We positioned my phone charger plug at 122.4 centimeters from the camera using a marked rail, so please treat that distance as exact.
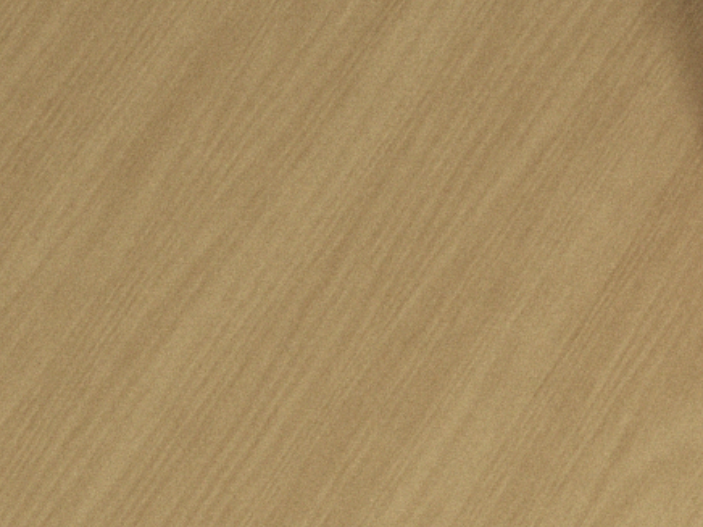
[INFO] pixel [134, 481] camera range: 85.7 centimeters
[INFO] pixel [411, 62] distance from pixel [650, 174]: 14.1 centimeters
